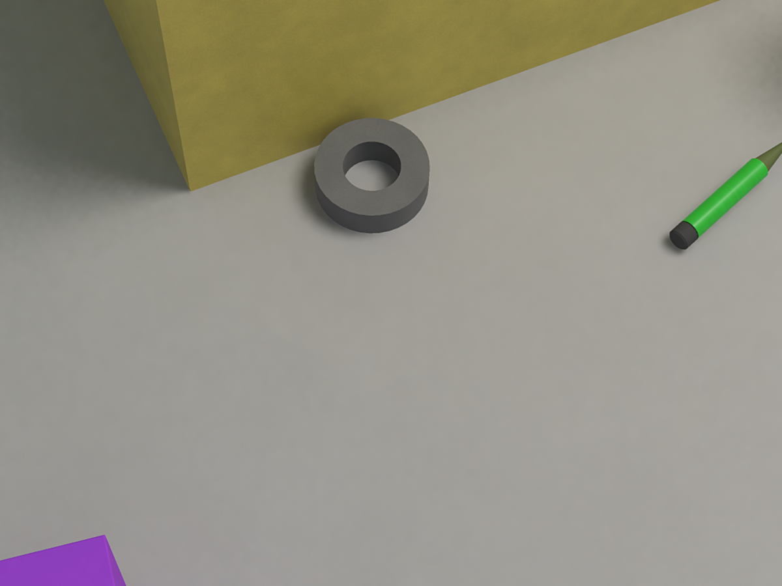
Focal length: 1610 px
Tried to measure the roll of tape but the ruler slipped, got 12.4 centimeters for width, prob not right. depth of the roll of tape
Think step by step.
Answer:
Actual size ≈ 6.2 cm
Endpoints: (315, 175), (429, 175)
Apparent size = 429 - 315 = 114 px
Depth = focal length · actual size / apparent size = 1610 · 6.2 / 114 = 87.6 cm
